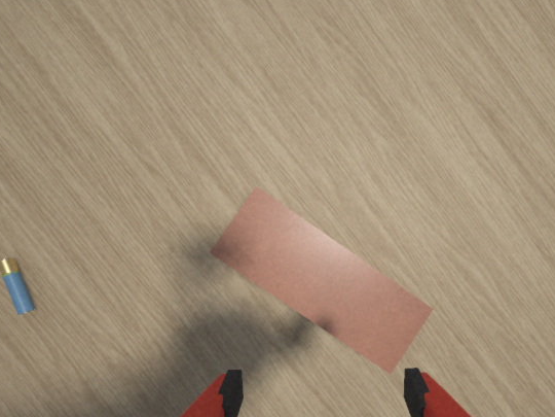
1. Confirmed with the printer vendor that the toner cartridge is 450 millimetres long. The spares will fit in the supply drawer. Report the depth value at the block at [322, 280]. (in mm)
The camera sees the block at [322, 280] at a depth of 227 mm.
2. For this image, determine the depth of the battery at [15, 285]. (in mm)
In camera coordinates, the battery at [15, 285] has a depth of 275 mm.
